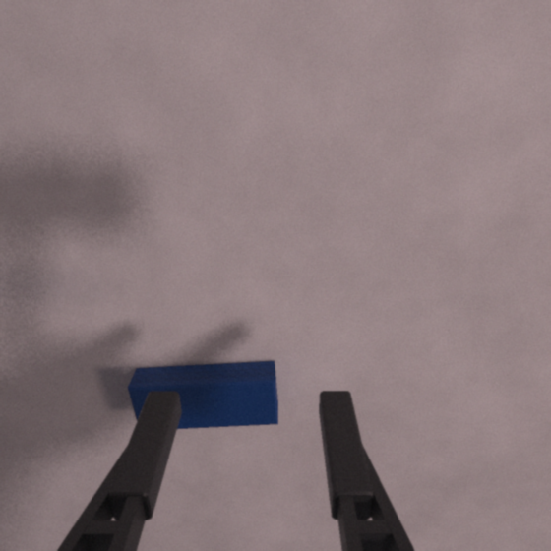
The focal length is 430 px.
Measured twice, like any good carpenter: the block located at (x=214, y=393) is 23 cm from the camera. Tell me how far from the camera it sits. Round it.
23 cm.

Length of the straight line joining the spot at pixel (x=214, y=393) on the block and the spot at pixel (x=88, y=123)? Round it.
Roughly 14 cm.

